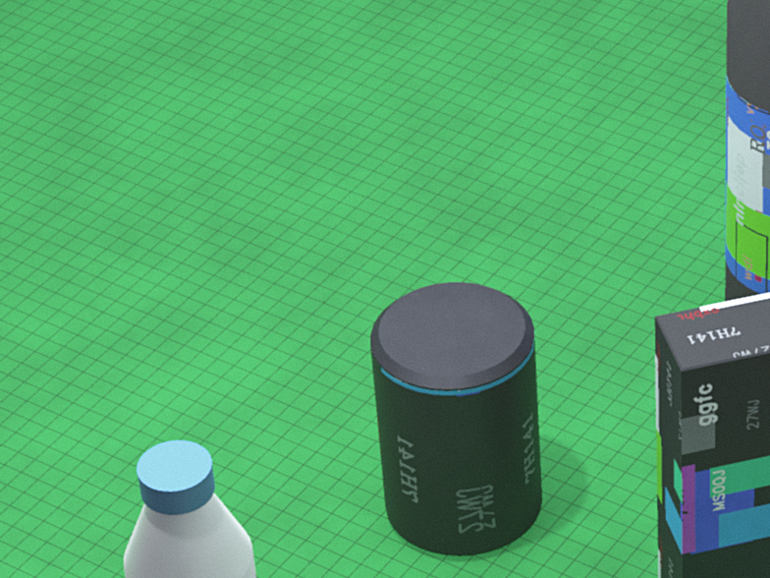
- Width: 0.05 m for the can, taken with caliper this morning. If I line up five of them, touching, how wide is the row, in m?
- 0.25 m
